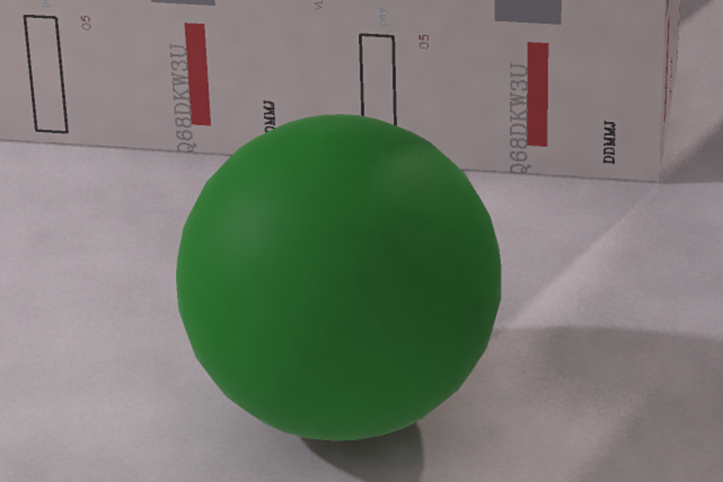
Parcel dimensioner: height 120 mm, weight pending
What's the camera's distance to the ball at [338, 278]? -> About 539 mm from the camera.
